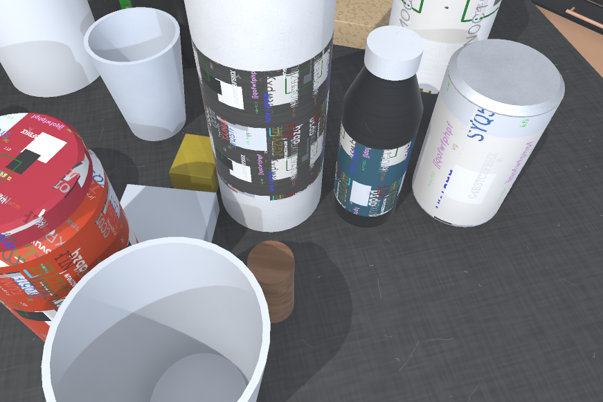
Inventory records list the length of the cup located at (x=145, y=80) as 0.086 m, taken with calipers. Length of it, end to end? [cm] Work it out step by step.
Actual span ~ 8.6 cm (from the question)
There's nothing to calculate: the length is 8.6 cm.
